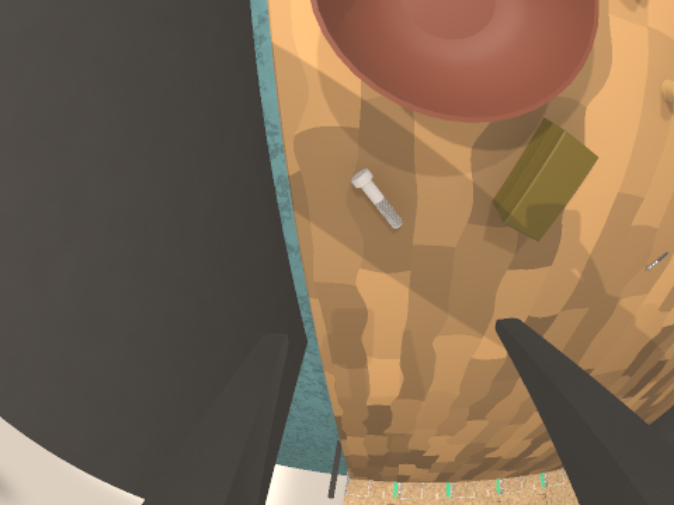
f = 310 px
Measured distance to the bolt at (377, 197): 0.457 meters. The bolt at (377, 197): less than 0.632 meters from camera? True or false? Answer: True
